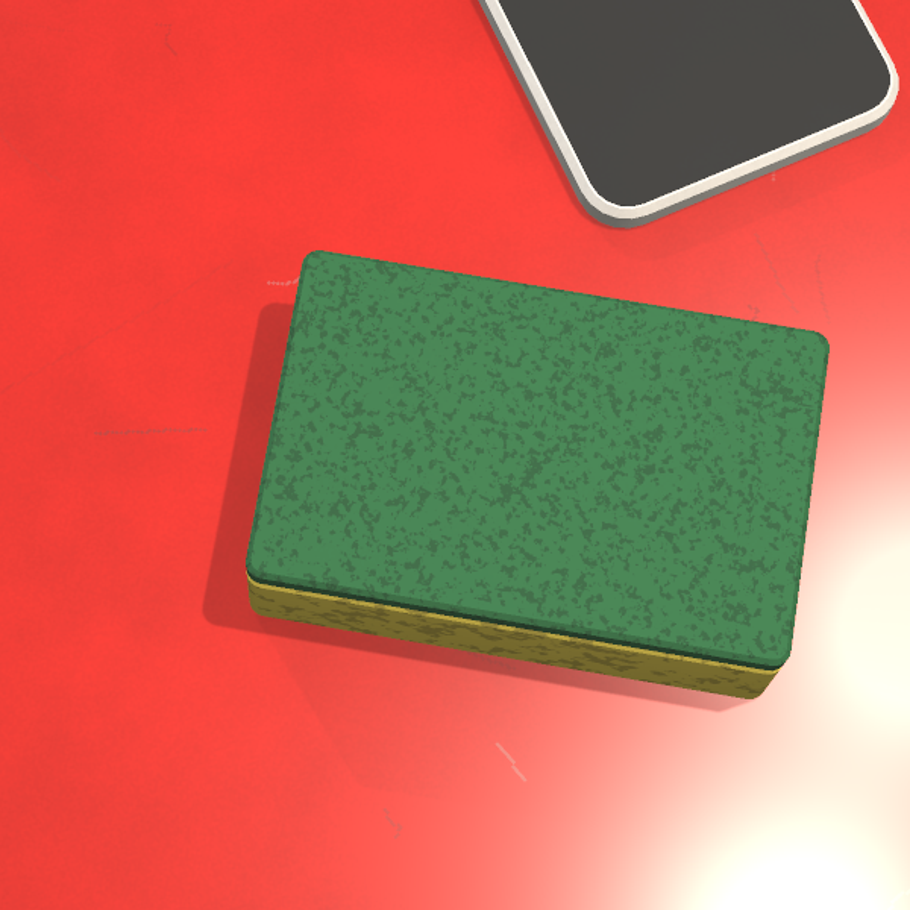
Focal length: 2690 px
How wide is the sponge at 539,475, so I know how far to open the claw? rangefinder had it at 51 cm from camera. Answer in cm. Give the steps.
Depth = 51.0 cm (from the question)
Edge pixels: (509, 658), (570, 291)
Size in the image = √((570 - 509)² + (658 - 291)²) = 372 px
True size = depth · size in the image / focal length = 51.0 · 372 / 2690 = 7.1 cm
